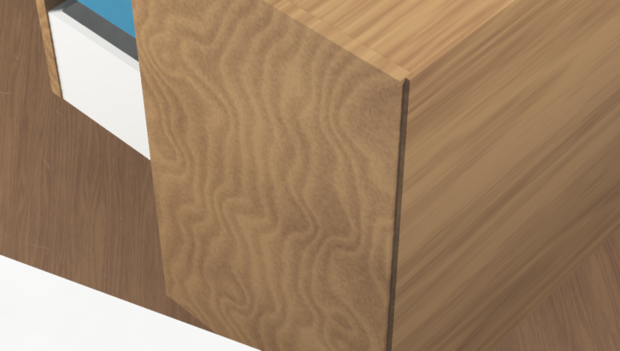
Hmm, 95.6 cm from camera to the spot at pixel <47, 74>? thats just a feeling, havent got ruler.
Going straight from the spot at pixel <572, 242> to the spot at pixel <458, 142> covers 32.5 cm.
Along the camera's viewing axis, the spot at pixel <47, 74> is 144.4 cm out.
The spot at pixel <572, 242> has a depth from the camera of 120.7 cm.
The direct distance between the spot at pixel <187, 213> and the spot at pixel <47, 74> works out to 39.6 cm.
